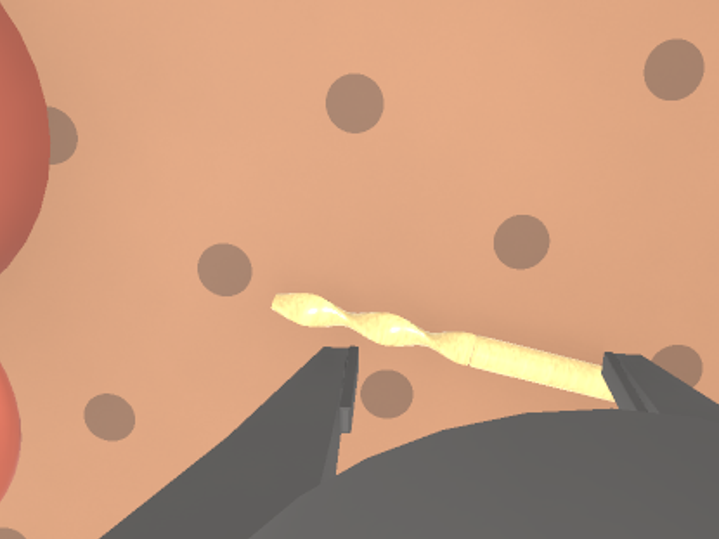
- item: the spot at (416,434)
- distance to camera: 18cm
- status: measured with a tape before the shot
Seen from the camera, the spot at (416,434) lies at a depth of 18cm.
